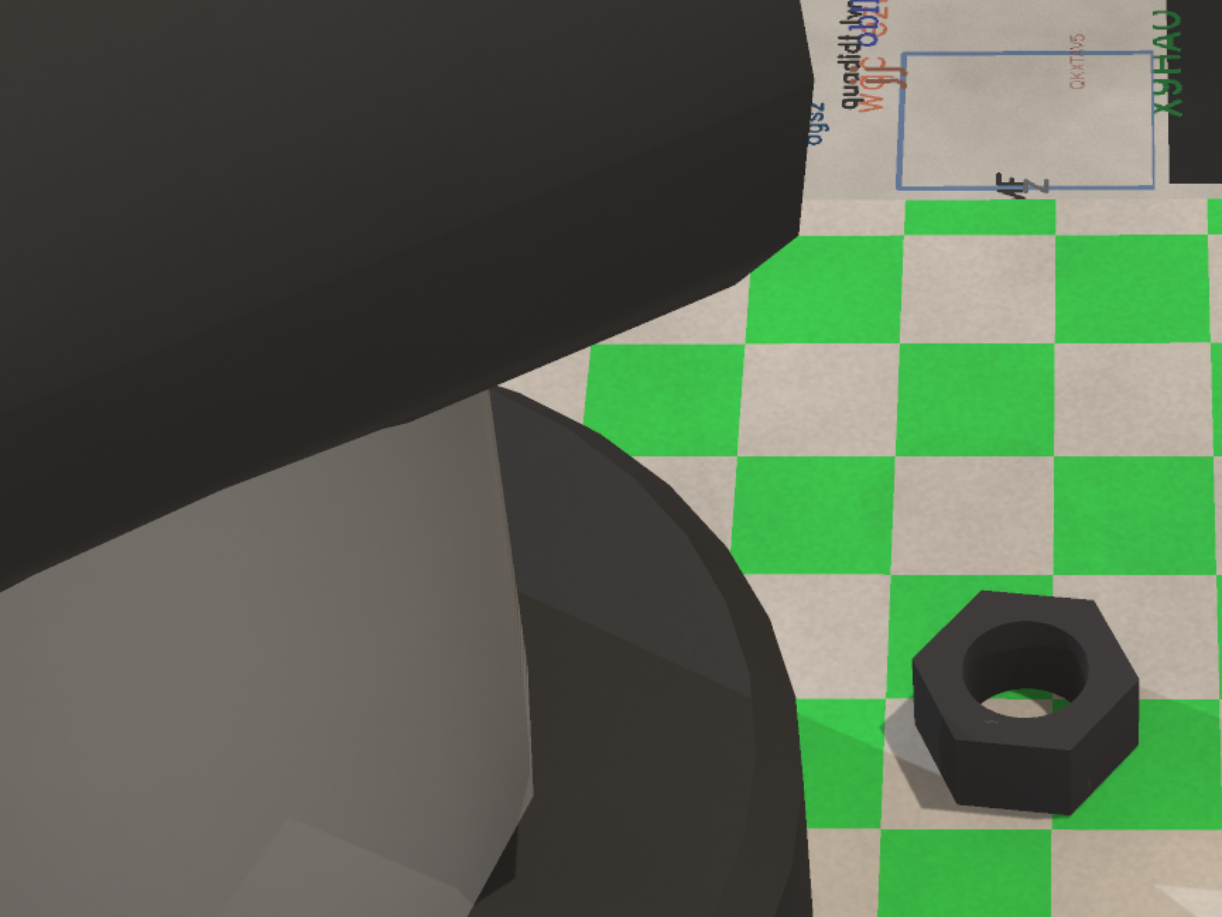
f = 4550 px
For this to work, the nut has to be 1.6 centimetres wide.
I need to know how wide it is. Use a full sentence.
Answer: The physical width of the nut comes out to 2.2 centimetres.
